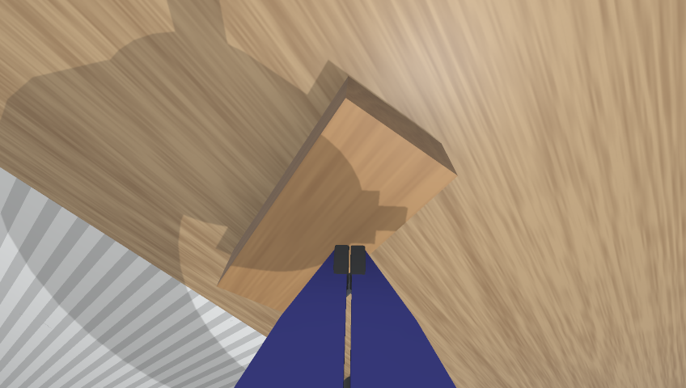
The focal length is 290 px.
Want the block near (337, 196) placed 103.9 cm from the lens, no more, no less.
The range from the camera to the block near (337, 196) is 12.6 cm.
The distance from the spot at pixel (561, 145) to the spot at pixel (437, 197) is 6.2 cm.
